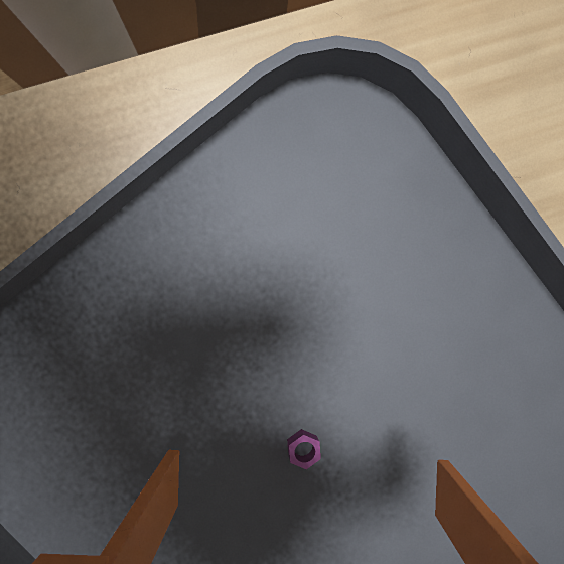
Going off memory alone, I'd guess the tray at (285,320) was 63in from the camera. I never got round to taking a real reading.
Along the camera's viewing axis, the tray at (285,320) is 7.5in out.
